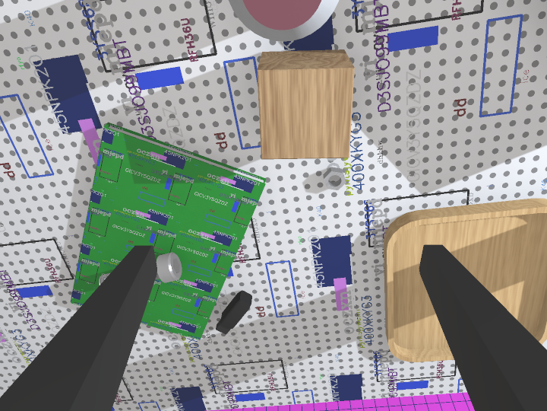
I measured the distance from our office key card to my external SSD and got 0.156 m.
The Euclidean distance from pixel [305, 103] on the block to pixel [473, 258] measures 0.23 m.
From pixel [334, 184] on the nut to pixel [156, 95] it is 0.156 m.
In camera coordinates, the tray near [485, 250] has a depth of 0.388 m.
